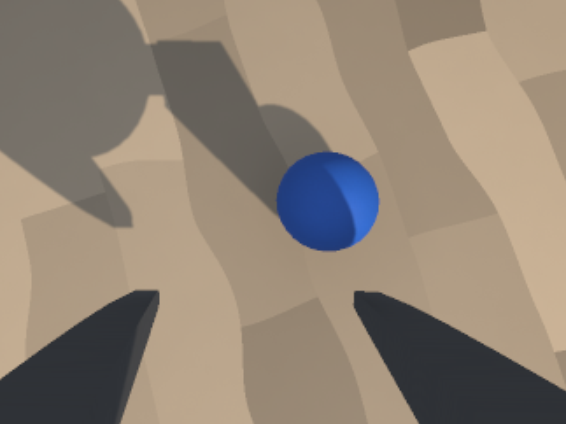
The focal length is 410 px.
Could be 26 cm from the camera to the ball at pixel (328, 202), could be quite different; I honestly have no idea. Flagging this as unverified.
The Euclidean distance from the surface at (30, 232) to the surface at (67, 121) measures 6 cm.
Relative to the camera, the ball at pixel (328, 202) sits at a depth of 16 cm.
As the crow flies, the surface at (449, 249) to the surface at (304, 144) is 8 cm.
